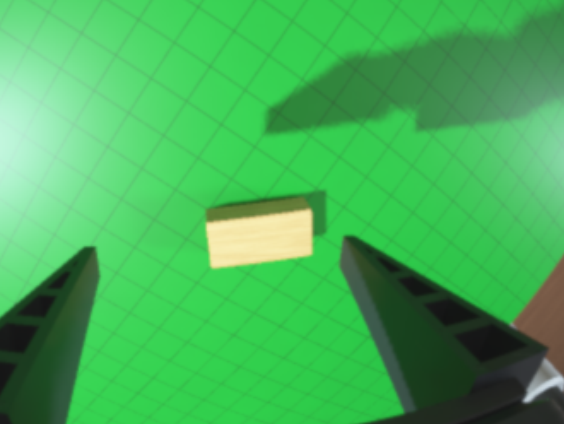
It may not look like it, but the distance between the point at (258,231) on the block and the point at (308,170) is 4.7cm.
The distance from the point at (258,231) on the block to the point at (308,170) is 4.7cm.
